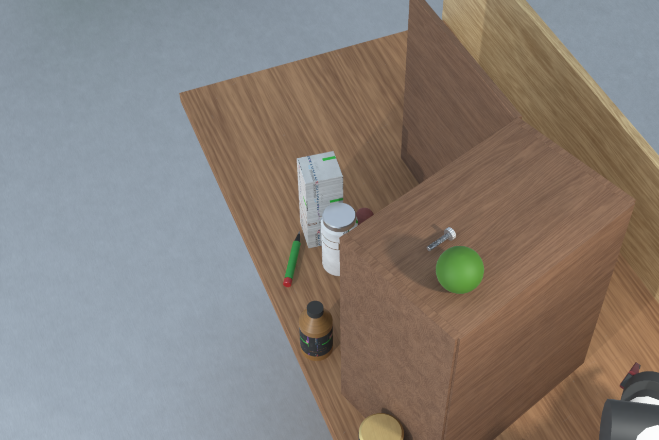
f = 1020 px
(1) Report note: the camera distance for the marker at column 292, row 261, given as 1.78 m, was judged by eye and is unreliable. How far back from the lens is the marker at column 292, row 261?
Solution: 2.01 m
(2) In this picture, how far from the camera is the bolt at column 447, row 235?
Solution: 1.48 m
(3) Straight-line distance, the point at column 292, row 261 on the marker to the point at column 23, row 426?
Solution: 1.06 m
